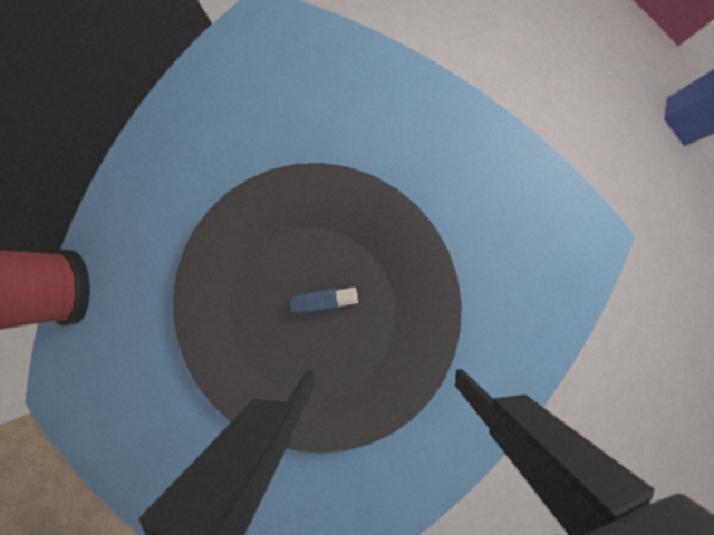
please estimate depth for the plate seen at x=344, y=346 24.2 centimetres
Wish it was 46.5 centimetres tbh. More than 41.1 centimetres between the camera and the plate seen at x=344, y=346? nope
